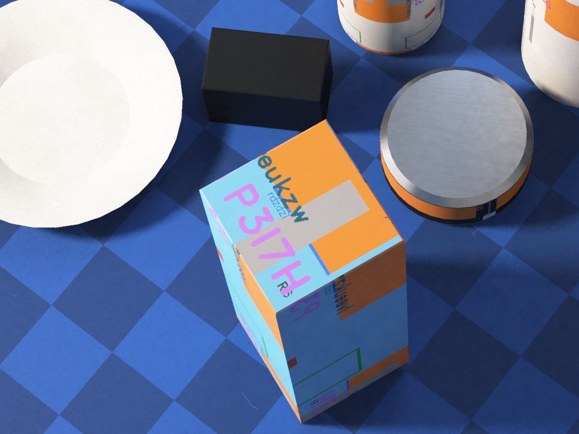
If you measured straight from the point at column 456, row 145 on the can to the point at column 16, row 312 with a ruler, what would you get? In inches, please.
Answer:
10.3
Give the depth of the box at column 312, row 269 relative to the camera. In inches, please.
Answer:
34.9
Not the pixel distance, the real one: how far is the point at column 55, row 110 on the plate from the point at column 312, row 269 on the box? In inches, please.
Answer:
11.8
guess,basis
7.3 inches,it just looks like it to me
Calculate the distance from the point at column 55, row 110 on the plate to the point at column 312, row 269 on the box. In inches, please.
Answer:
11.8
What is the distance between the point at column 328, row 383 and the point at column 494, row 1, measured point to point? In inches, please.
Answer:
10.4
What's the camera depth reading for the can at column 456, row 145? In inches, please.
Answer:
42.3
